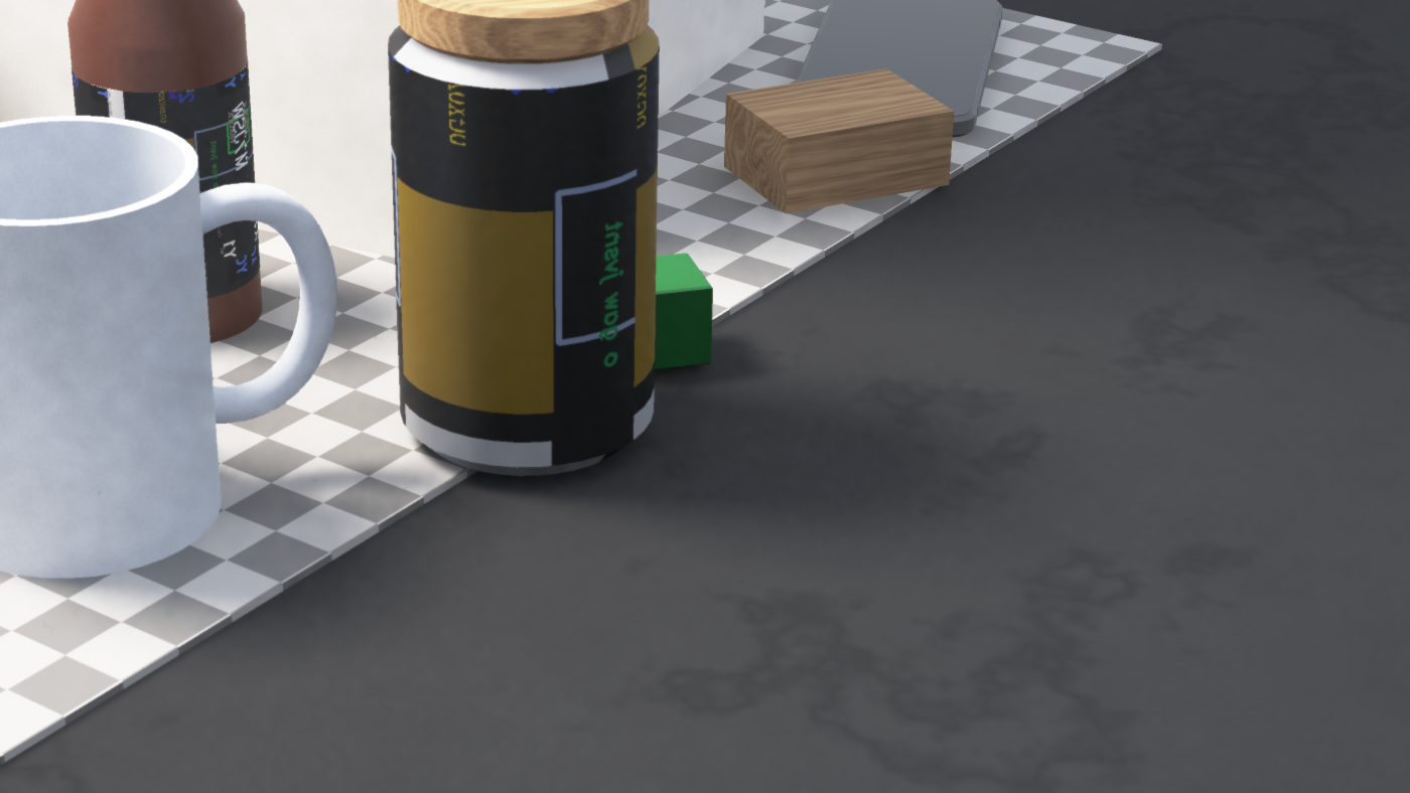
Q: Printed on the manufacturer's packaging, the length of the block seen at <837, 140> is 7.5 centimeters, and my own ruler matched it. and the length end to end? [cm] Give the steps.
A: Actual size ≈ 7.5 cm (your figure)
So the length is 7.5 cm.
